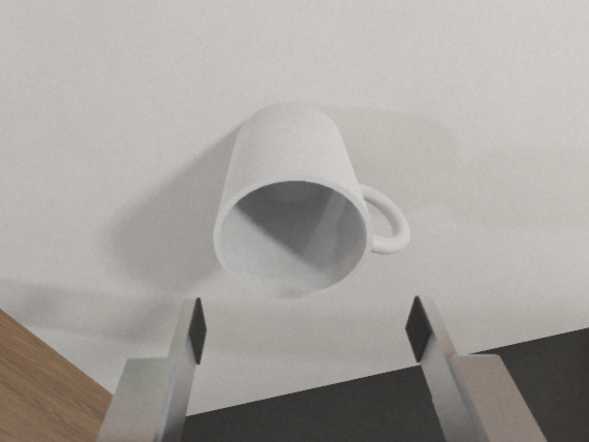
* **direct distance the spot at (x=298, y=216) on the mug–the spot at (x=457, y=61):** 140 mm
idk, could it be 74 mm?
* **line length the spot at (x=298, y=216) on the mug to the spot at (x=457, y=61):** 140 mm
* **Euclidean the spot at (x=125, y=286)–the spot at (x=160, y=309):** 41 mm
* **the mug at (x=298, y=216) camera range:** 256 mm
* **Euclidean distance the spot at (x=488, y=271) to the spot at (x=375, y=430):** 202 mm
